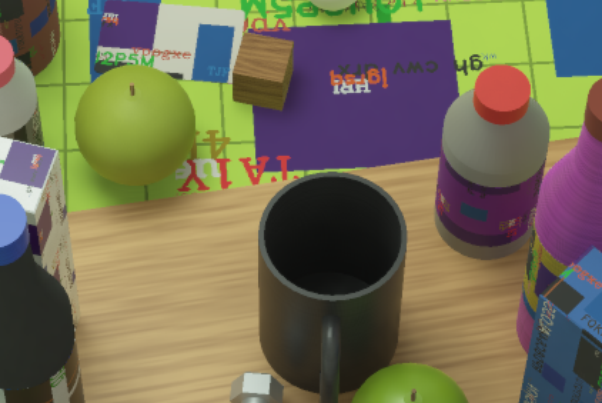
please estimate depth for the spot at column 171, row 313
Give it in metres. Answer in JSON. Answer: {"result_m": 1.4}
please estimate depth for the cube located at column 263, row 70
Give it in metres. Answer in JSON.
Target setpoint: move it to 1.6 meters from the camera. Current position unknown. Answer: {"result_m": 1.45}
